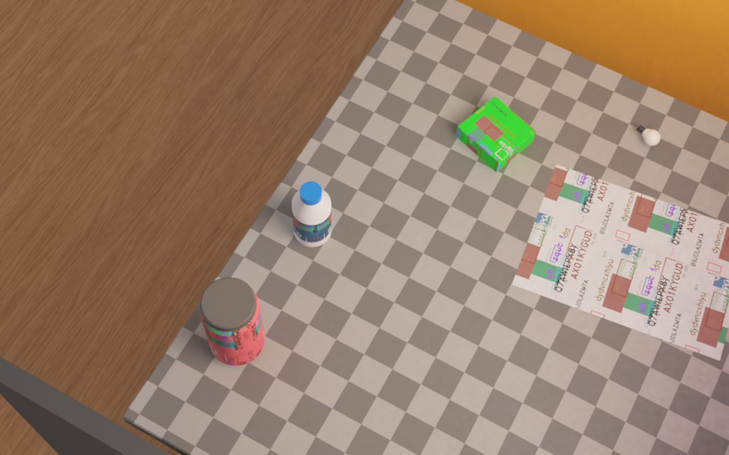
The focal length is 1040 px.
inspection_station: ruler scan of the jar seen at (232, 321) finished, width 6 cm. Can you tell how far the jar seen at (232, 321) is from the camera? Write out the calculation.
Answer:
Physical size ≈ 6.0 cm (given)
Edge pixels: (204, 328), (260, 314)
Size in the image = √((260 − 204)² + (328 − 314)²) = 58 px
Distance = focal length × physical size / size in the image = 1040 × 6.0 / 58 = 107.6 cm
